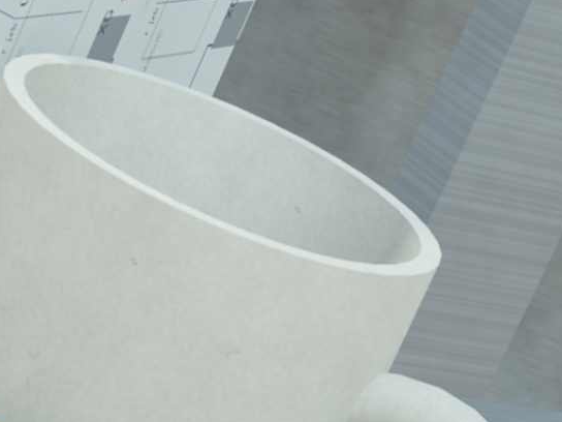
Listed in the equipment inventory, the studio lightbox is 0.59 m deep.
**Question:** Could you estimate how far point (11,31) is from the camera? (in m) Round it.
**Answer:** 0.49 m

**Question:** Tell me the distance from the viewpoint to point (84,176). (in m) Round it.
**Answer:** 0.45 m

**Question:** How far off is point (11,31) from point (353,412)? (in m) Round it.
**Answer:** 0.08 m

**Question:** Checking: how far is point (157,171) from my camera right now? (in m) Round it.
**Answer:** 0.51 m

